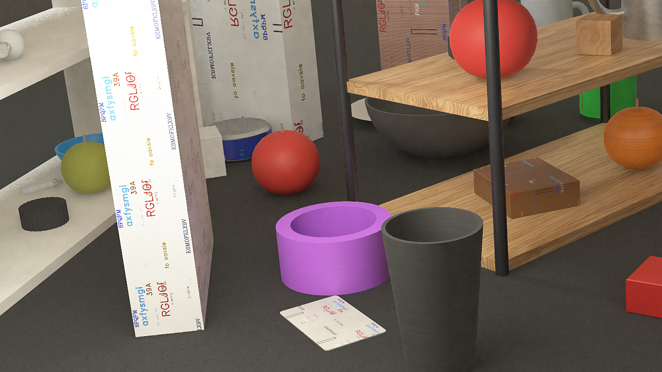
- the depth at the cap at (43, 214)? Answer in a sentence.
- The camera sees the cap at (43, 214) at a depth of 112.4 centimetres.
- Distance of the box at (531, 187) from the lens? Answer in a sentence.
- The camera sees the box at (531, 187) at a depth of 104.3 centimetres.
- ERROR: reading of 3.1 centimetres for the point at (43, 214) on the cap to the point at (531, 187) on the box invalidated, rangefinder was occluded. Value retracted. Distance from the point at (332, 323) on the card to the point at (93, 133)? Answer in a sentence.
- Measured point to point, the point at (332, 323) on the card and the point at (93, 133) are 65.1 centimetres apart.
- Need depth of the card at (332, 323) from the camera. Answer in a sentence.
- The camera sees the card at (332, 323) at a depth of 88.6 centimetres.
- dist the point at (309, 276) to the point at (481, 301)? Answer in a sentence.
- A string stretched from the point at (309, 276) to the point at (481, 301) would measure 14.7 centimetres.
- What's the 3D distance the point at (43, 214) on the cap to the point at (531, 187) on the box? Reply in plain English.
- Straight-line distance, the point at (43, 214) on the cap to the point at (531, 187) on the box: 48.7 centimetres.
